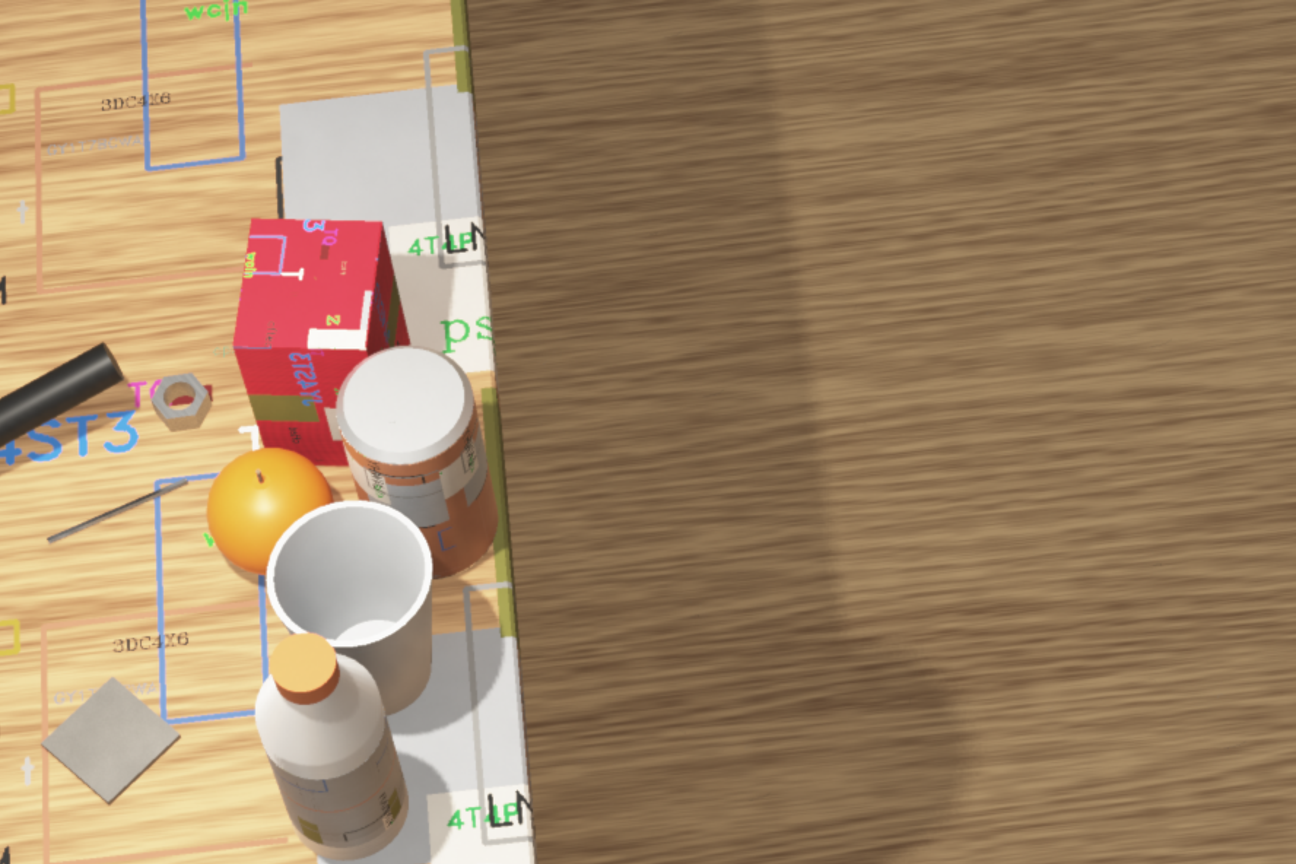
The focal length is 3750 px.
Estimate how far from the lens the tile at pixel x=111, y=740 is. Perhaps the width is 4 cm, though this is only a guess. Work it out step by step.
Real size ≈ 4.9 cm
Edges: (76, 775), (146, 705)
Size in pixels = √((146 - 76)² + (775 - 705)²) = 99 px
Distance = focal length × real size / size in pixels = 3750 × 4.9 / 99 = 185.6 cm
